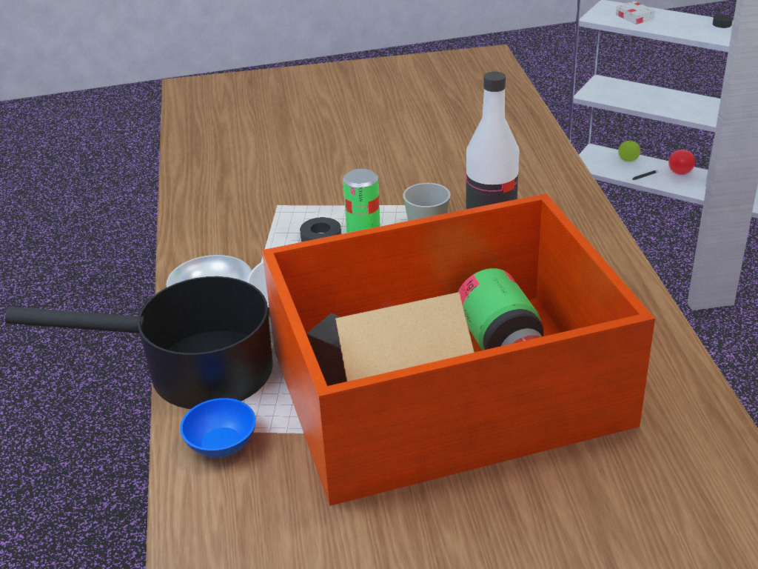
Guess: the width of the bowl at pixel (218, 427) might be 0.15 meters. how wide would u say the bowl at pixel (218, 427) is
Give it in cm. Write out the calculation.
Depth ≈ 130.2 cm
Edges: (181, 432), (254, 423)
Size in pixels = sqrt((254 - 181)^2 + (432 - 423)^2) = 74 px
Focal length ≈ 1050 px
Real size = depth * size in pixels / focal length = 130.2 * 74 / 1050 = 9.2 cm
